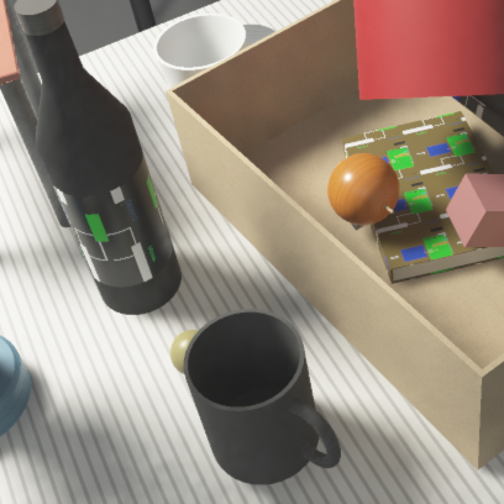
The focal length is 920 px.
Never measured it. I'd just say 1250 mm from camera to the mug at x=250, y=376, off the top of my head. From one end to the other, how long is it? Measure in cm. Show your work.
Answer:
Depth ≈ 67.0 cm
Opposite edges: (226, 312), (286, 478)
Size in the image = √((286 - 226)² + (478 - 312)²) = 177 px
True size = depth × size in the image / focal length = 67.0 × 177 / 920 = 12.9 cm
